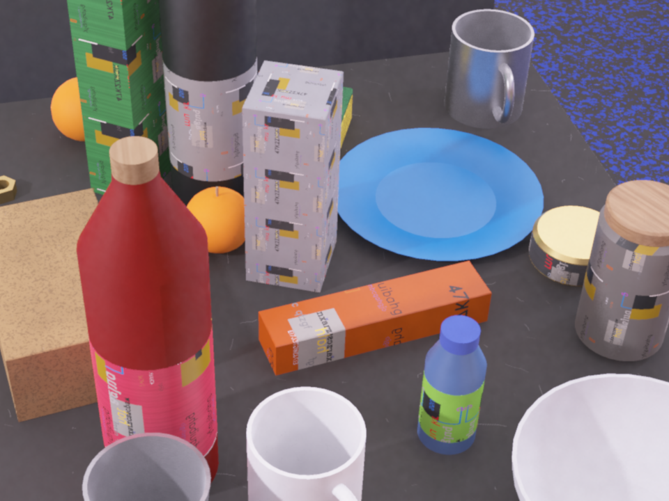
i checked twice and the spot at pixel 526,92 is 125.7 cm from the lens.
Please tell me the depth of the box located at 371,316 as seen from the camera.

The box located at 371,316 is at a depth of 95.4 cm.

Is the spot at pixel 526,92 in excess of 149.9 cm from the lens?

No

